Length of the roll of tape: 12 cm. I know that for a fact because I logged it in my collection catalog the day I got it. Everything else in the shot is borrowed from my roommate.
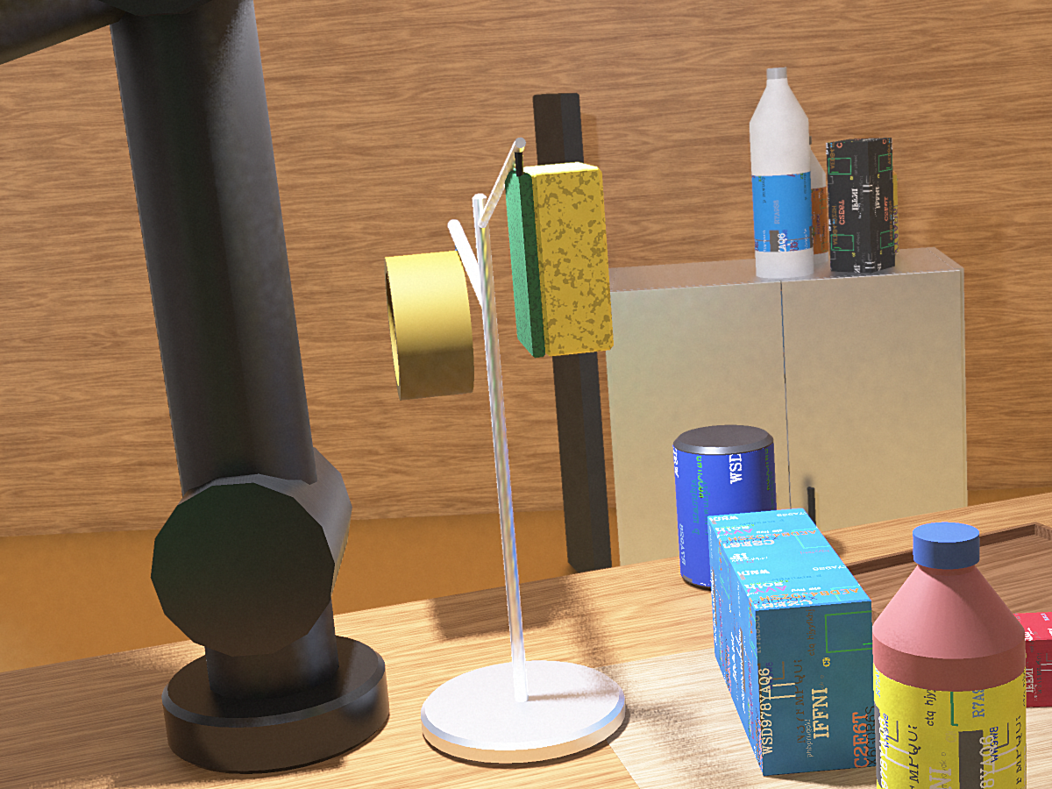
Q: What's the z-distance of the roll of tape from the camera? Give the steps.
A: Physical span = 12.0 cm (your figure)
Edges: (423, 254), (437, 395)
Span in pixels = √((437 − 423)² + (395 − 254)²) = 142 px
Focal length ≈ 1480 px
Distance from the camera = focal length × physical span ÷ span in pixels = 1480 × 12.0 ÷ 142 = 125.1 cm
